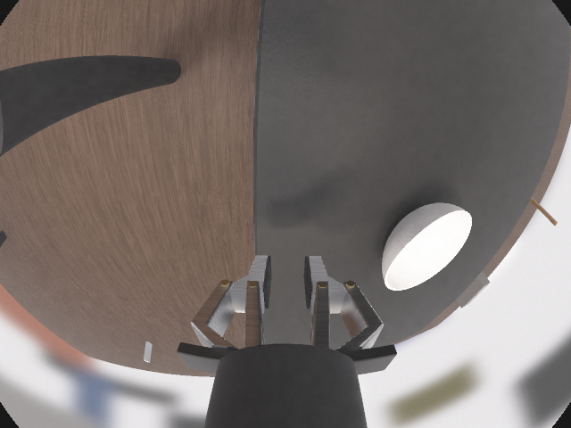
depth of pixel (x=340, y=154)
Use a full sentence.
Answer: Relative to the camera, pixel (x=340, y=154) sits at a depth of 15.4 cm.
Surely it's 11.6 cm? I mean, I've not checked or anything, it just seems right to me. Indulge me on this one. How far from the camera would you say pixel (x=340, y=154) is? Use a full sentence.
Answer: Pixel (x=340, y=154) sits 15.4 cm from the camera.
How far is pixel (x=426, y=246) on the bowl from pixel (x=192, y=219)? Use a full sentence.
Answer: A straight line from pixel (x=426, y=246) on the bowl to pixel (x=192, y=219) would be 90.4 cm long.
